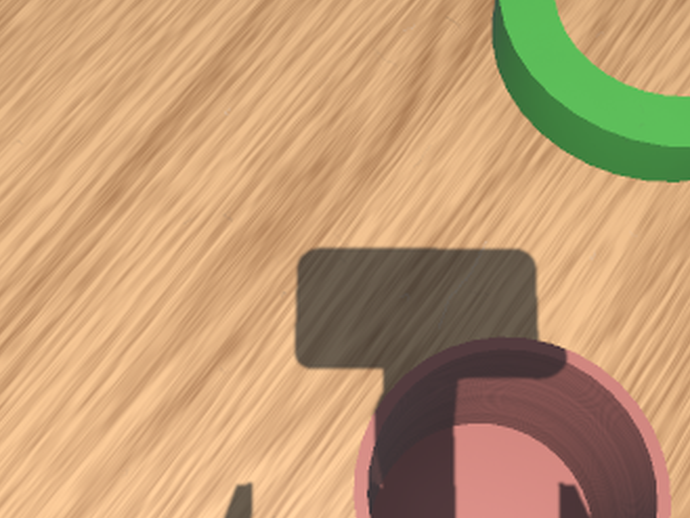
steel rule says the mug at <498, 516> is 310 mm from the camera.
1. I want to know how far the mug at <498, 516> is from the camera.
310 mm
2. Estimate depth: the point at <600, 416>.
about 262 mm
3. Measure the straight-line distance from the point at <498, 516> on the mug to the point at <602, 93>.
about 139 mm
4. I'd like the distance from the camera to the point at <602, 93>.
about 340 mm
